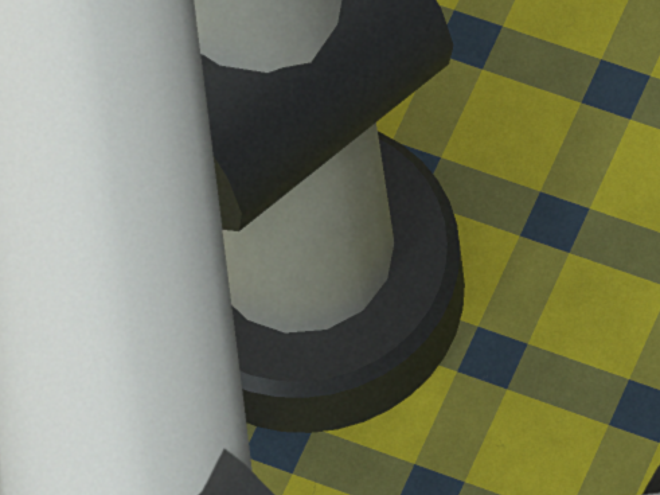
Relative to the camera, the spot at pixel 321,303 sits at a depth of 196 centimetres.
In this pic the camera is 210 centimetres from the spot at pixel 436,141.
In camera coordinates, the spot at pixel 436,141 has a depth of 210 centimetres.
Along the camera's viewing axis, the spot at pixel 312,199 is 195 centimetres out.
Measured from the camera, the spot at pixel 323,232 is 197 centimetres away.
